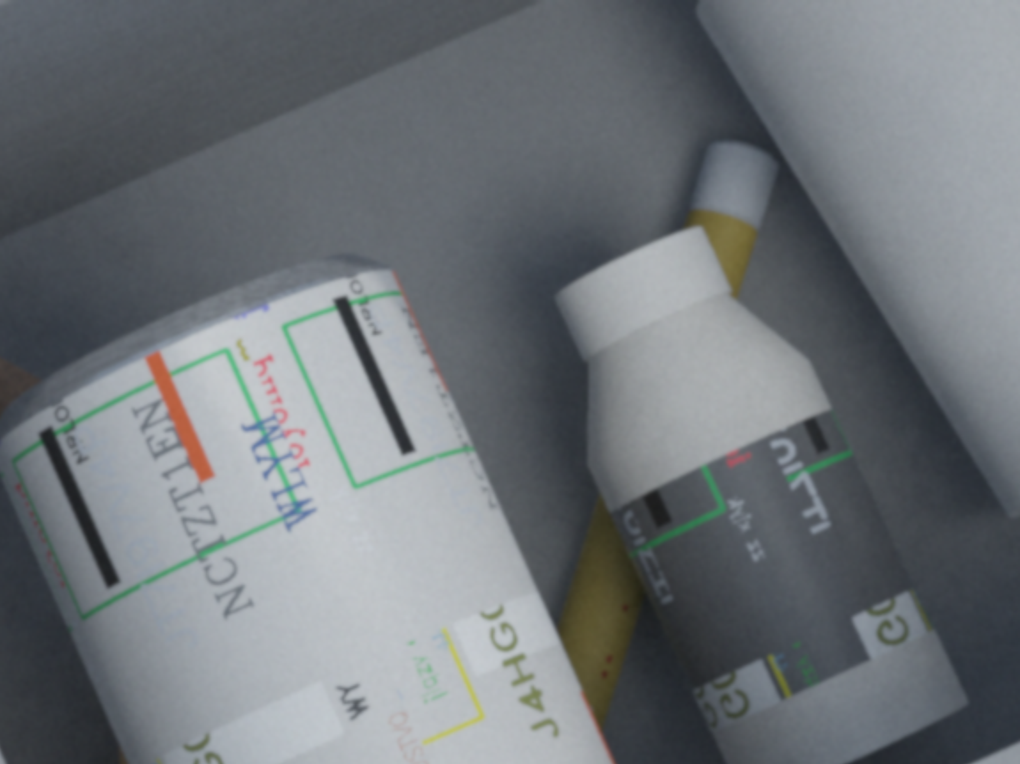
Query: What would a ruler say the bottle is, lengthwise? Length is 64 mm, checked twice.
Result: The overall length of the bottle works out to 64 mm.
